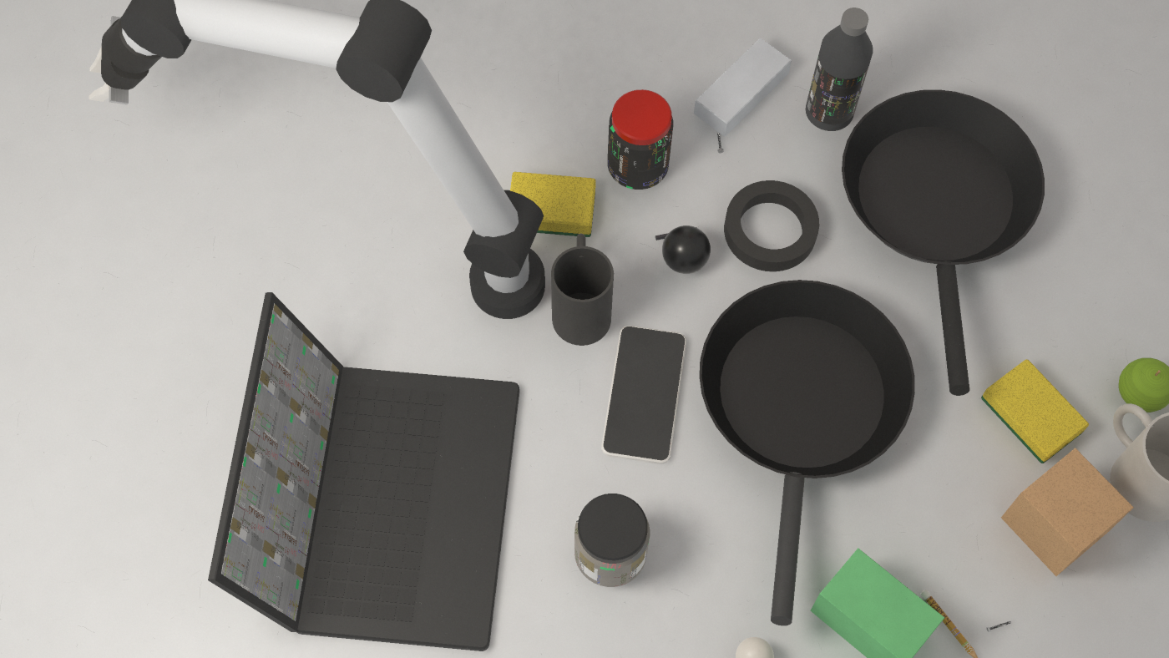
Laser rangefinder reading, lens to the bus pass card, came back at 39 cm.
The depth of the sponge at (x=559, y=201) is 183 cm.
